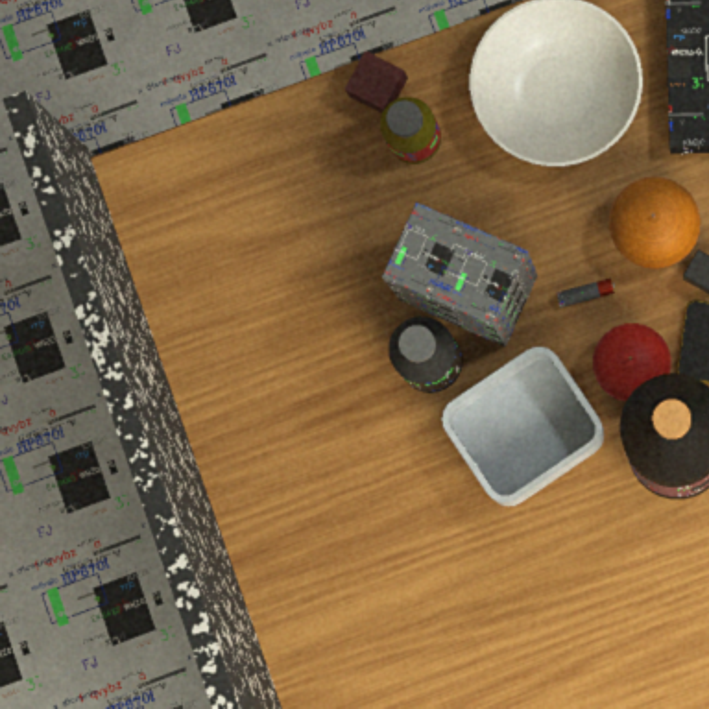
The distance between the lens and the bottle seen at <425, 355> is 3 metres.
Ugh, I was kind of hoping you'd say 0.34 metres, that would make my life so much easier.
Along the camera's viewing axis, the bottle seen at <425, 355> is 3 metres out.
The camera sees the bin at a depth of 3.13 metres.
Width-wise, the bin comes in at 0.12 metres.
